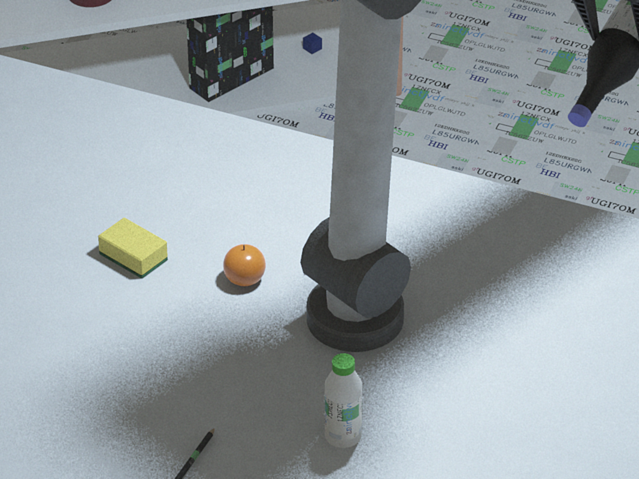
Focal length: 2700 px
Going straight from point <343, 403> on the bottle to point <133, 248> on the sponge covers 0.48 meters.
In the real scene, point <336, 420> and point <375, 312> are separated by 0.21 meters, point to point.
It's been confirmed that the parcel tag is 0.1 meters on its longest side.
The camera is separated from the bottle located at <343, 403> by 3.58 meters.
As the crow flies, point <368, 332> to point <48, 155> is 0.65 meters.
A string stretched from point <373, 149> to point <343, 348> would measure 0.33 meters.
